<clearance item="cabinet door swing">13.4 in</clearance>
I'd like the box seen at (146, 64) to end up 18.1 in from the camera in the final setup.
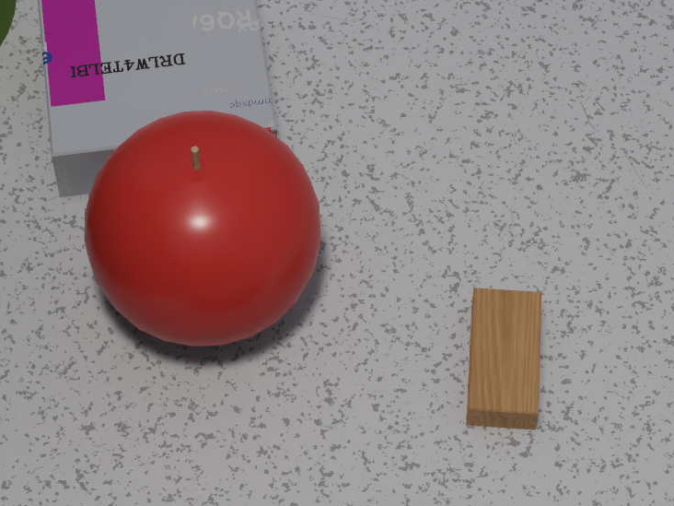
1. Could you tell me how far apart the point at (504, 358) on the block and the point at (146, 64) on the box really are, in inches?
About 6.7 in
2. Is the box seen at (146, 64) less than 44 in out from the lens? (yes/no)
Yes
